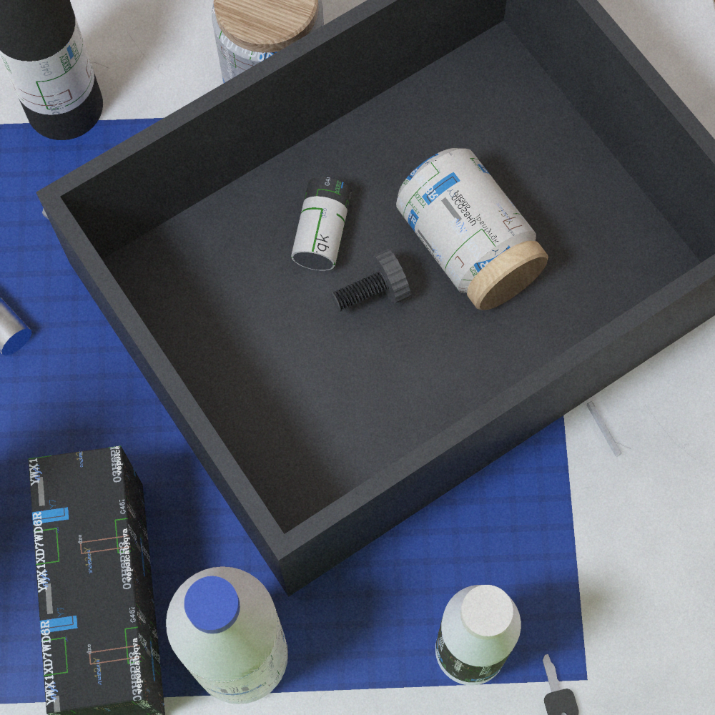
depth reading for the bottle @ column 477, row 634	85.8 centimeters
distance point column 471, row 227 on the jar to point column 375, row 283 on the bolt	8.2 centimeters
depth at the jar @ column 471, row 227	103.1 centimeters
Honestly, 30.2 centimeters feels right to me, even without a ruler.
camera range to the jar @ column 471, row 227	103.1 centimeters
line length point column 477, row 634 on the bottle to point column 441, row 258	30.2 centimeters
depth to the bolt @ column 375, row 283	106.2 centimeters
